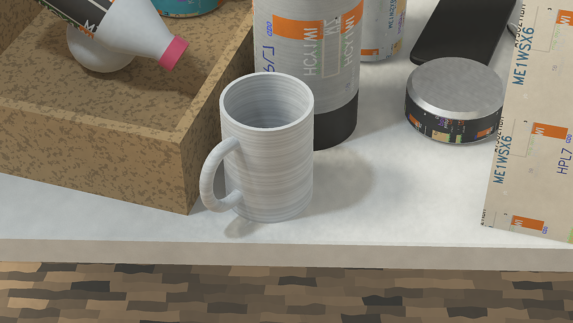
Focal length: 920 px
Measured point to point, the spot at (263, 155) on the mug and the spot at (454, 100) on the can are 19.3 centimetres apart.
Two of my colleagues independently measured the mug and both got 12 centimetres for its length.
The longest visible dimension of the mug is 12 centimetres.
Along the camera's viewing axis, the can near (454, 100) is 80.6 centimetres out.
